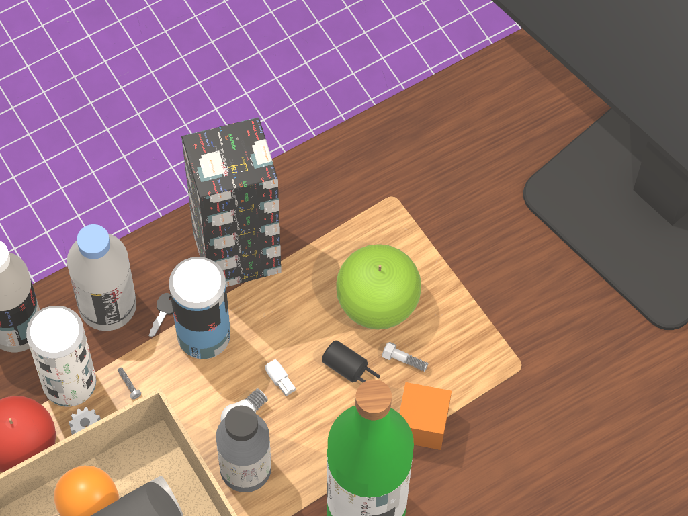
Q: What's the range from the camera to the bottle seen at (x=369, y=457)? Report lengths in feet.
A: 6.1
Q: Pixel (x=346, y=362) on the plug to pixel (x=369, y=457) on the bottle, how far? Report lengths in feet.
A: 0.8
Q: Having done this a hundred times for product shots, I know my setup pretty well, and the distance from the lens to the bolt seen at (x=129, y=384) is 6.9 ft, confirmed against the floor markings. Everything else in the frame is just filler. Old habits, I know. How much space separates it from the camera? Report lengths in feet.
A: 6.9
